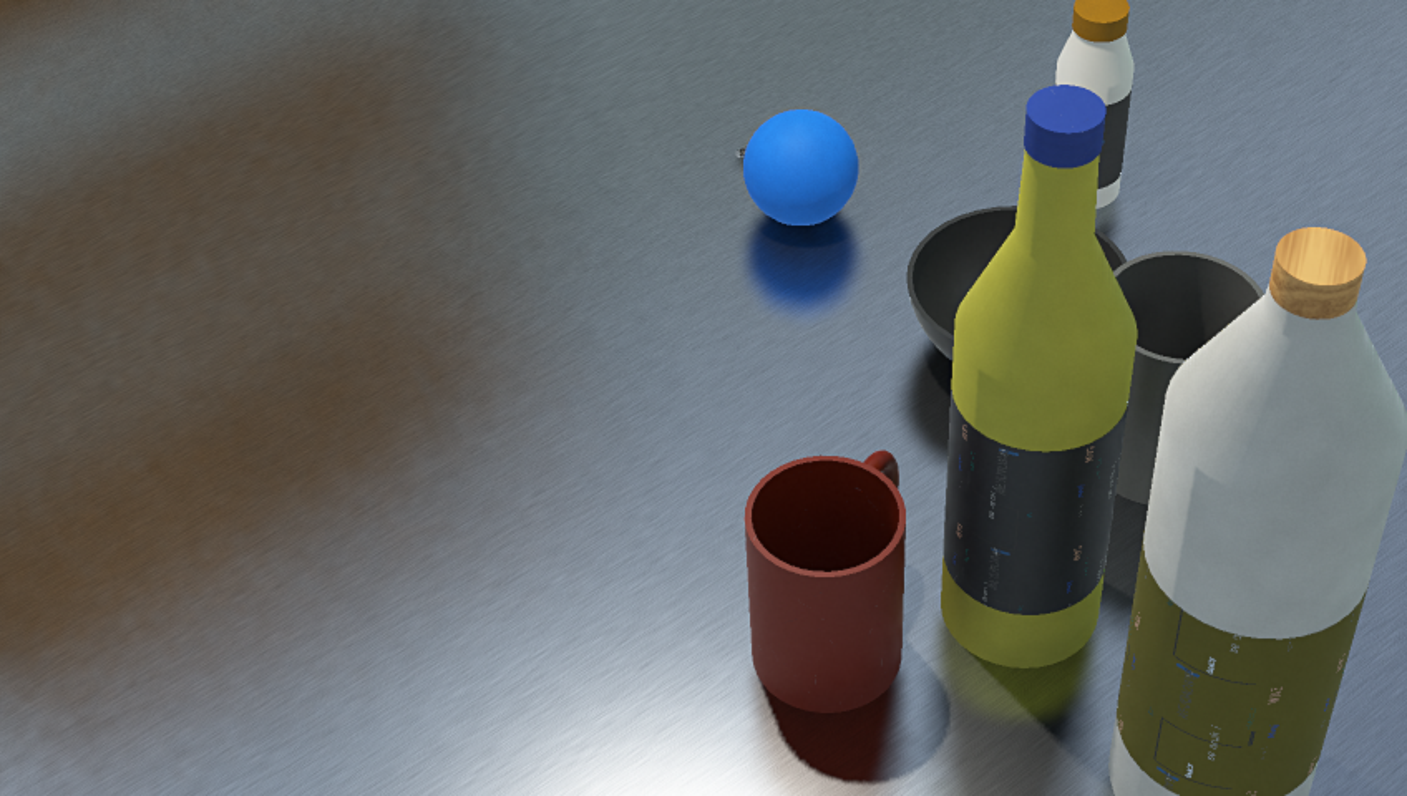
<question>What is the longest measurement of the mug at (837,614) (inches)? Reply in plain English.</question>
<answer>Estimated 4.7 inches.</answer>
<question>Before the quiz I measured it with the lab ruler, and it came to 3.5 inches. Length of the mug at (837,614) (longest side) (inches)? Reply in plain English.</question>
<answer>3.5 inches, as you mentioned.</answer>
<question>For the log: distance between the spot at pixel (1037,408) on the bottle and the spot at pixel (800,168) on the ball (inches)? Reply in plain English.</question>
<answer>It comes to 10.1 inches.</answer>
